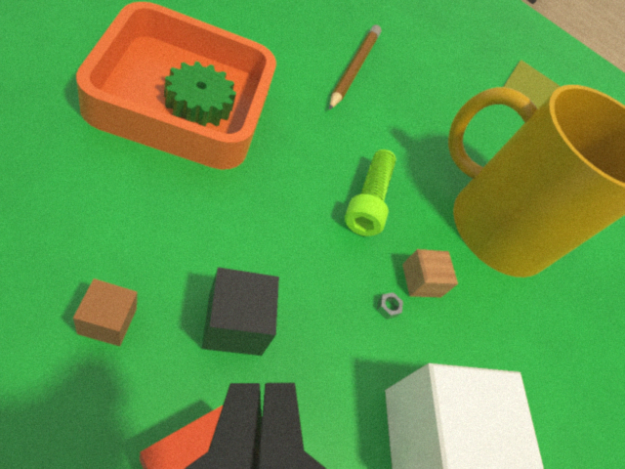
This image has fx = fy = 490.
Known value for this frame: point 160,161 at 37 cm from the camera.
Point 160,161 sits 37 cm from the camera.
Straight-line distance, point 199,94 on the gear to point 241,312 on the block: 19.3 cm.
